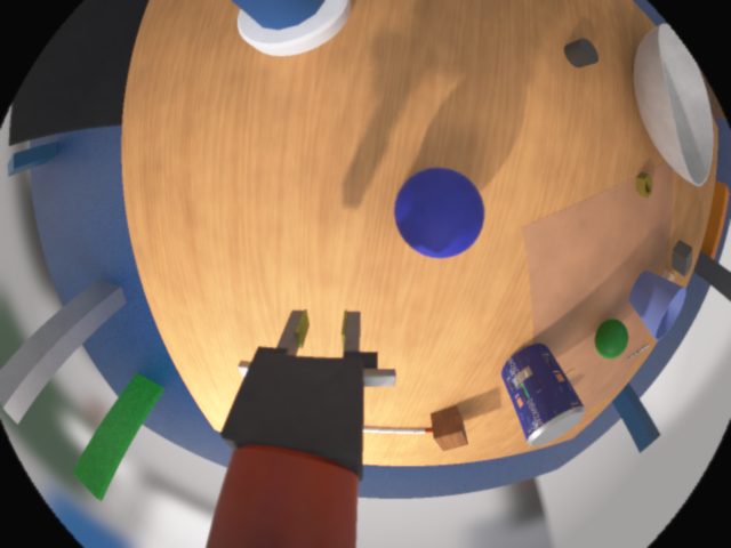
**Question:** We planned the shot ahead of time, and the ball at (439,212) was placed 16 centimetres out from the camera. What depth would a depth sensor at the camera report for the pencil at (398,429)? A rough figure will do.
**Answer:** It's 42 centimetres away.

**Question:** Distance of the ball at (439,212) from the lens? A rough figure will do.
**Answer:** According to the information above, 16 centimetres.

